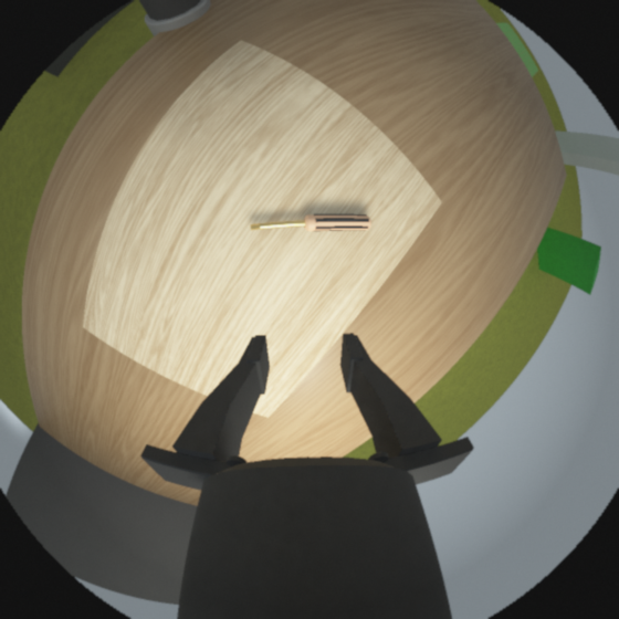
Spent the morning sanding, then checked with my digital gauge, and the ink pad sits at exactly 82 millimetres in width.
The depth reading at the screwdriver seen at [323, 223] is 223 millimetres.
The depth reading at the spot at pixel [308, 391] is 349 millimetres.
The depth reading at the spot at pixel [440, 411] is 2067 millimetres.
